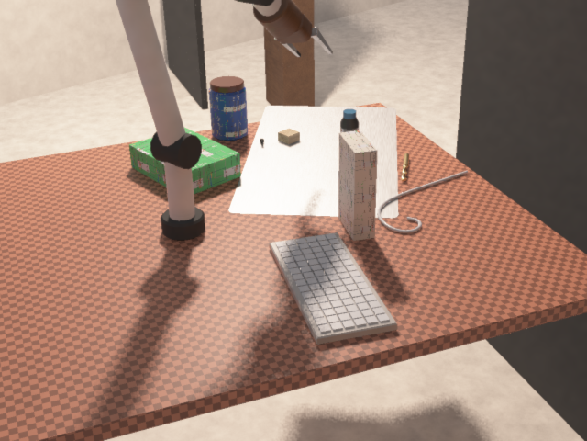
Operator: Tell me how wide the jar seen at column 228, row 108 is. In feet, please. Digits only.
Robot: 0.3
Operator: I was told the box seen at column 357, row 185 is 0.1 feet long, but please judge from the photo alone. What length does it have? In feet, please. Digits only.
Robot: 0.7
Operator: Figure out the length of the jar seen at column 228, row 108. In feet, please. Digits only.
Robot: 0.5
